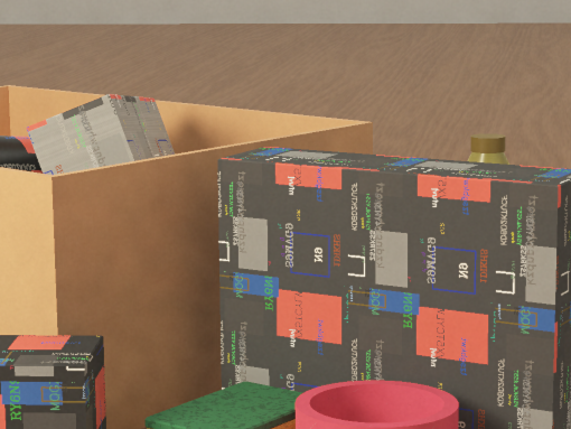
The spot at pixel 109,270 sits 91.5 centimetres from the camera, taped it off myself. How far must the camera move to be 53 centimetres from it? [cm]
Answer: 38.5 centimetres
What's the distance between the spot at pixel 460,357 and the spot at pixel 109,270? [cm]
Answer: 18.9 centimetres
